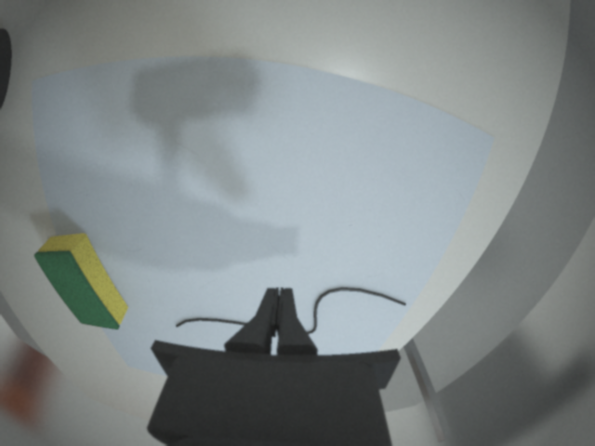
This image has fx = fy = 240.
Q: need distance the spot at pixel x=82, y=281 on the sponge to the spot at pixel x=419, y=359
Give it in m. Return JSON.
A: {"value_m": 2.227}
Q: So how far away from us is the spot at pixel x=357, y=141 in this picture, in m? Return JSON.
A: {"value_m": 0.14}
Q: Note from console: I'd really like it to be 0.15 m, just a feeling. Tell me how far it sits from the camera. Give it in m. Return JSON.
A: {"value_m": 0.14}
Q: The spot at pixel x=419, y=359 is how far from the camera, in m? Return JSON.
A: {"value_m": 1.649}
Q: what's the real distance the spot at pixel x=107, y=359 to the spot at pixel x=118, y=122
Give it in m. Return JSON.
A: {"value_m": 0.397}
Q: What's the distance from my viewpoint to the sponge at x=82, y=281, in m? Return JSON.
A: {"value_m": 0.141}
